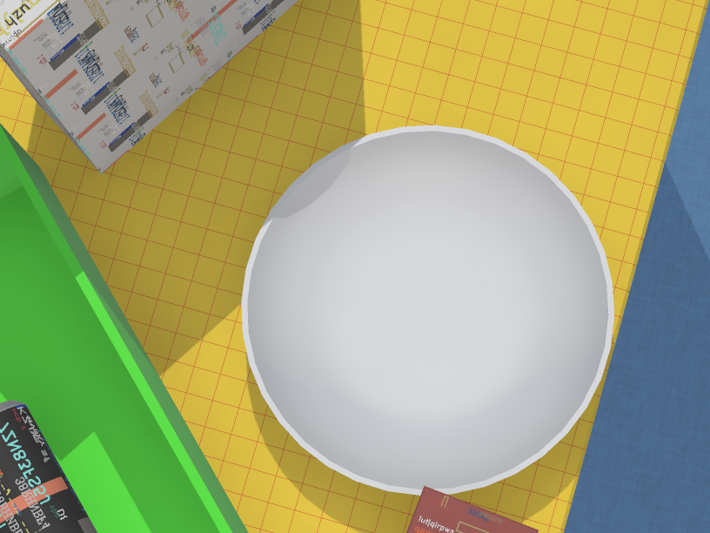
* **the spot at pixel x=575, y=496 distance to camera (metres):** 2.06
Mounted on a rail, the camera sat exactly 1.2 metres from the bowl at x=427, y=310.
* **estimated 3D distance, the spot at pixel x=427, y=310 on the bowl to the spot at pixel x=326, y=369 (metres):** 0.063
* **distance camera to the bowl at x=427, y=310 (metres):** 1.2
